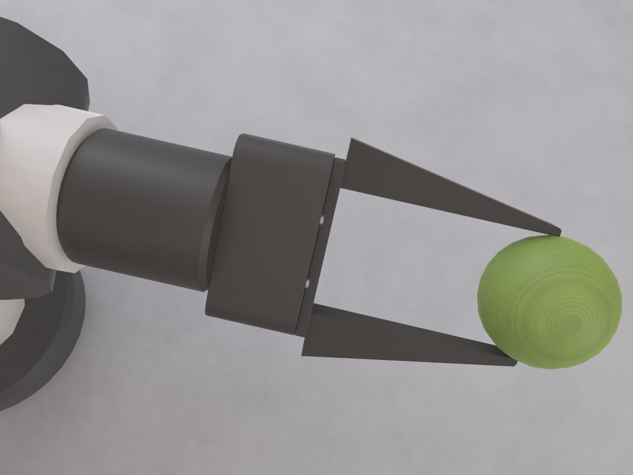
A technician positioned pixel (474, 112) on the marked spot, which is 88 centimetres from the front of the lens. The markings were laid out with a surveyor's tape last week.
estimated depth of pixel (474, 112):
88 centimetres
